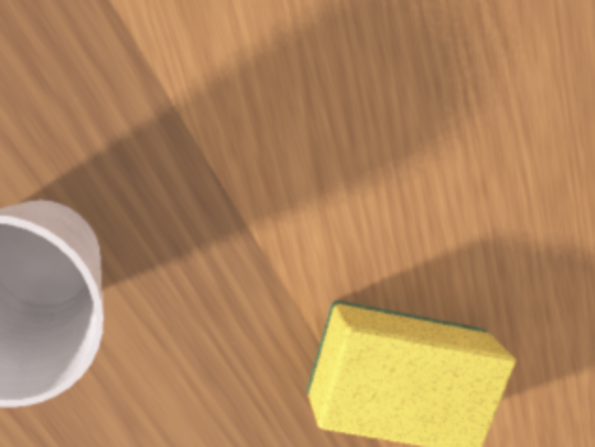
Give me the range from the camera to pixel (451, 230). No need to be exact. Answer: 38 centimetres, roughly.
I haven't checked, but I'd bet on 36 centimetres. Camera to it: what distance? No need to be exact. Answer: Depth: 38 centimetres.
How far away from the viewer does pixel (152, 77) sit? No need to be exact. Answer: Approximately 34 centimetres.
